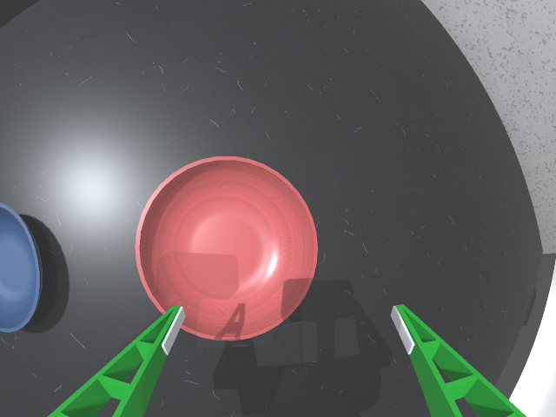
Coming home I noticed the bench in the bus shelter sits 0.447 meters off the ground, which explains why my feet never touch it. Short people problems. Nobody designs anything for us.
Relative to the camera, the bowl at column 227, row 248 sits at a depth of 0.205 meters.
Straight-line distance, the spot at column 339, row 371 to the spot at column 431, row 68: 0.482 meters.
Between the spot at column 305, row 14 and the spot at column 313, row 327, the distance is 0.369 meters.
